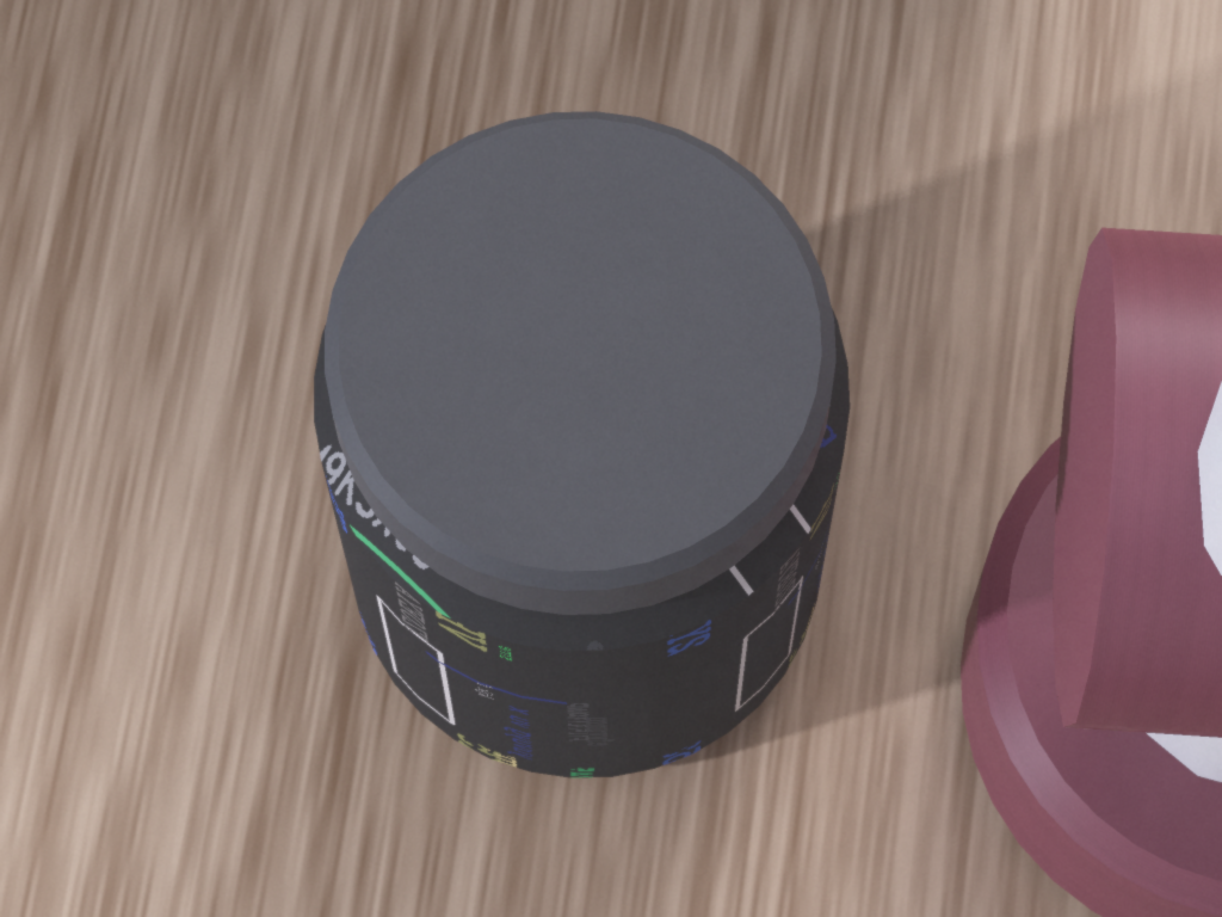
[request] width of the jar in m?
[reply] Width-wise, the jar comes in at 0.072 metres.
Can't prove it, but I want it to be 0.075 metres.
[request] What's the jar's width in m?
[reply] The jar has a width of 0.072 metres.
